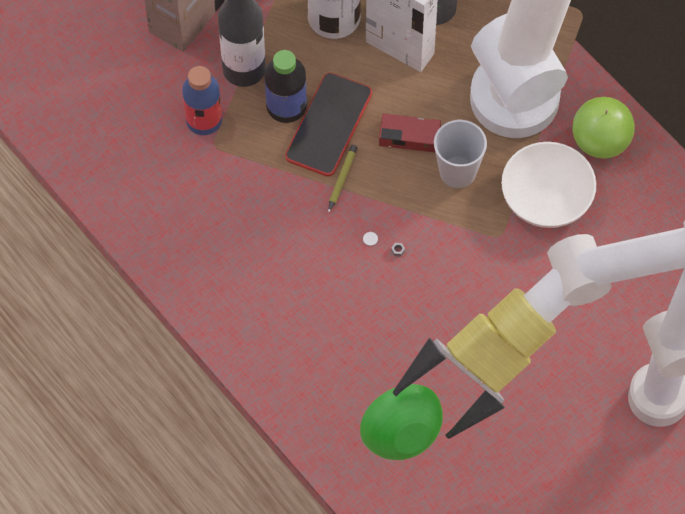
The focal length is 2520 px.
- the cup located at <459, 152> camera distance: 3.42 m
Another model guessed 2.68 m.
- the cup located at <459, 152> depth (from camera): 3.42 m
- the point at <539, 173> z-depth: 3.42 m
